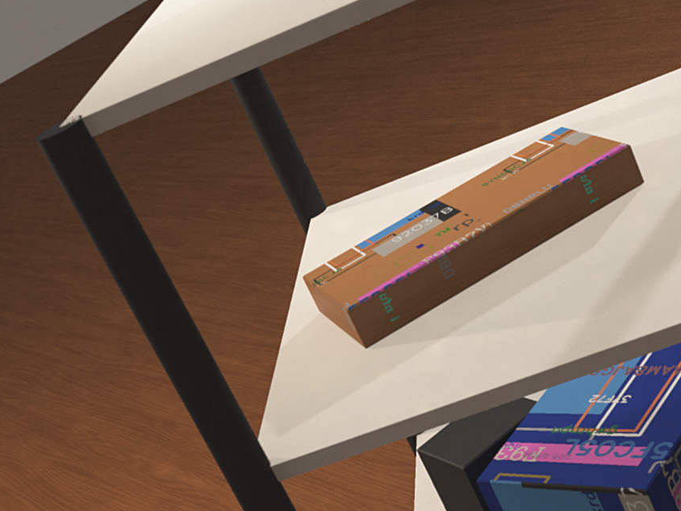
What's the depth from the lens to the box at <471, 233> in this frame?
Approx. 575 mm.
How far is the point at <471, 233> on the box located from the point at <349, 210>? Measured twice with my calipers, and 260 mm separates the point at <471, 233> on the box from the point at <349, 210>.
260 mm.
